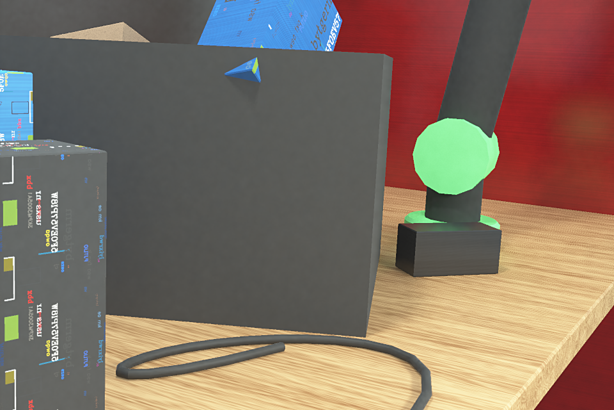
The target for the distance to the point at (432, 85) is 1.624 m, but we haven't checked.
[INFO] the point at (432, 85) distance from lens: 1.407 m
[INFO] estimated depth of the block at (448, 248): 0.851 m
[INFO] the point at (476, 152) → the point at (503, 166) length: 0.457 m
